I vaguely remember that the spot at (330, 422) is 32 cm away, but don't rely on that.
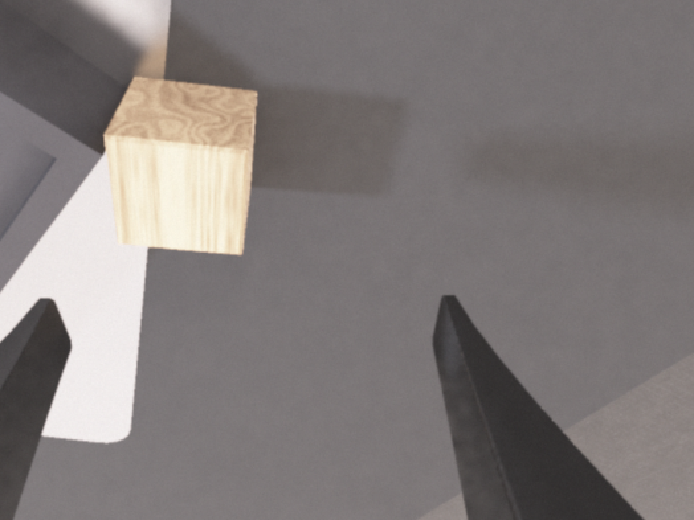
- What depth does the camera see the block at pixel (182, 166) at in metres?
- 0.13 m
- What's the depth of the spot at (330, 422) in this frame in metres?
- 0.265 m
